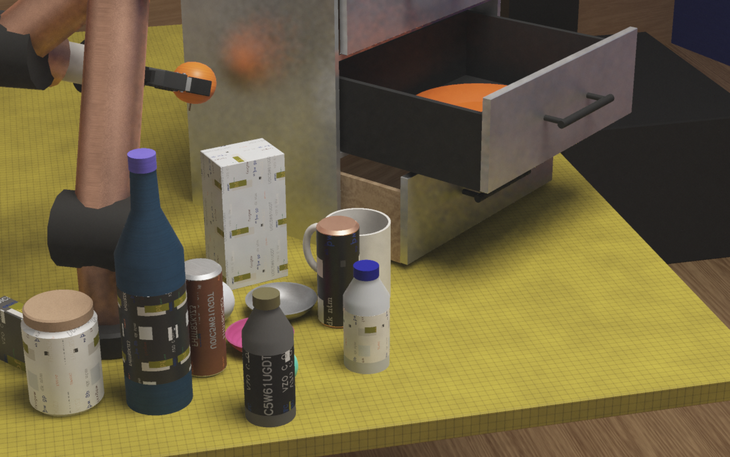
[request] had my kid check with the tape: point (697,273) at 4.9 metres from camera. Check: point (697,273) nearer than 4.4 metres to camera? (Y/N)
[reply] N
